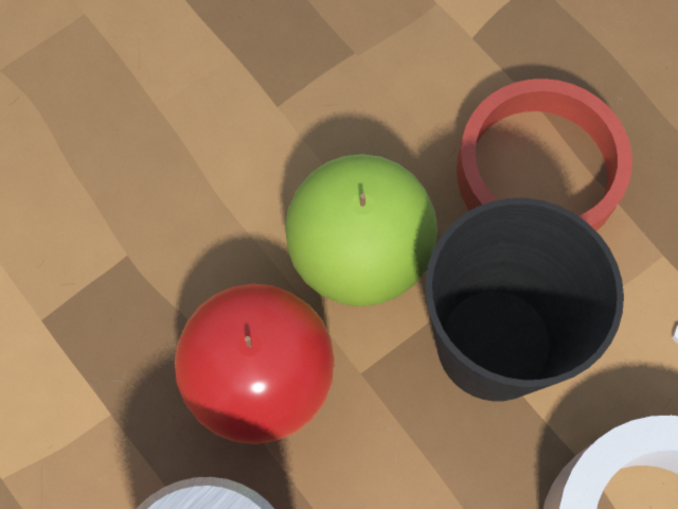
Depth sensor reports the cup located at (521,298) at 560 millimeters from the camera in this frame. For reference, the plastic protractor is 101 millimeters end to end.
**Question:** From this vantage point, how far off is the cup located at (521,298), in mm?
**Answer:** 560 millimeters

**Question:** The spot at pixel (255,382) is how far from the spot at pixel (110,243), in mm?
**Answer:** 143 millimeters

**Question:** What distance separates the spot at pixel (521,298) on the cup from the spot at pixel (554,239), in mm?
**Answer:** 68 millimeters

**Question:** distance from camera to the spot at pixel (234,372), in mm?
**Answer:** 481 millimeters

